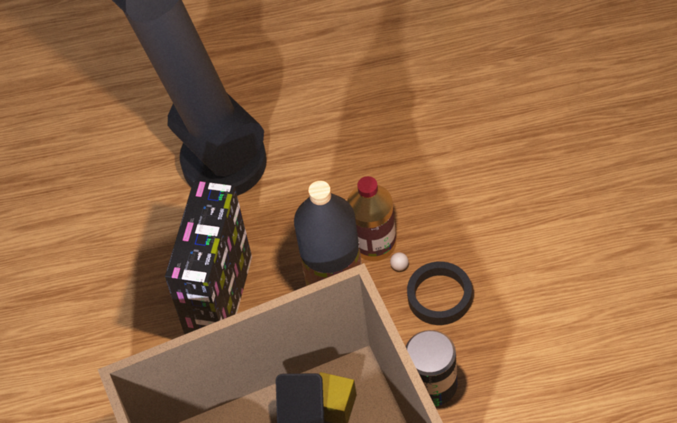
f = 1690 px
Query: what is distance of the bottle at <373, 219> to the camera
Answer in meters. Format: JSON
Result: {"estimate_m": 2.54}
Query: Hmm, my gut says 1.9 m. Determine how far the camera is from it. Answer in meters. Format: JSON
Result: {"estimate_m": 2.54}
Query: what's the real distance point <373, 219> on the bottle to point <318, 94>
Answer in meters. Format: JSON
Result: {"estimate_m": 0.36}
